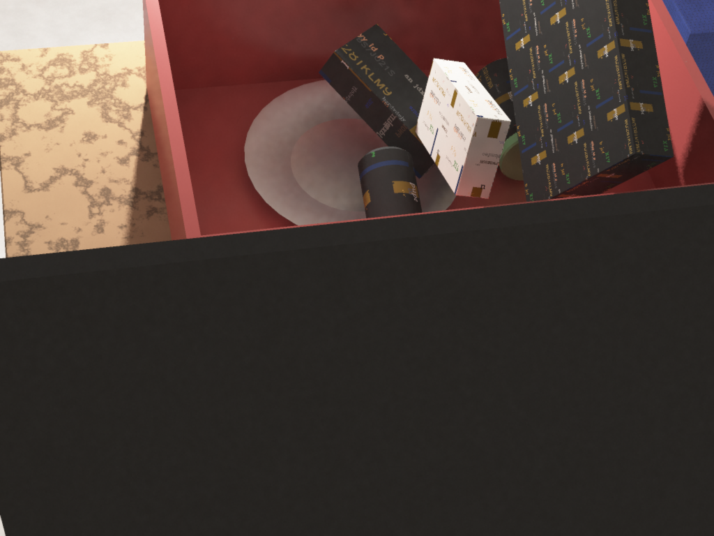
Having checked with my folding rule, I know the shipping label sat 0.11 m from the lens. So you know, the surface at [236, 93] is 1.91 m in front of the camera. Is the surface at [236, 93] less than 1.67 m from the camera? No.
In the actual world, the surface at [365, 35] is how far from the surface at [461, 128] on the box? 0.29 m.
